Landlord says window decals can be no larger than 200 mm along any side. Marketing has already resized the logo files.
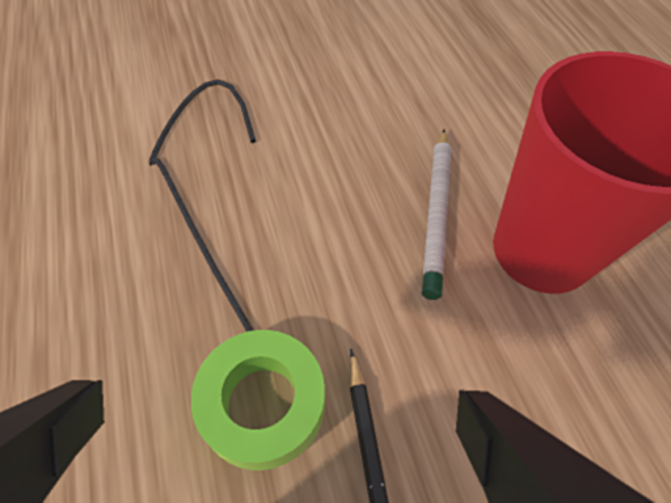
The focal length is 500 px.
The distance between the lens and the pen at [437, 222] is 277 mm.
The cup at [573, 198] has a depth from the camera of 195 mm.
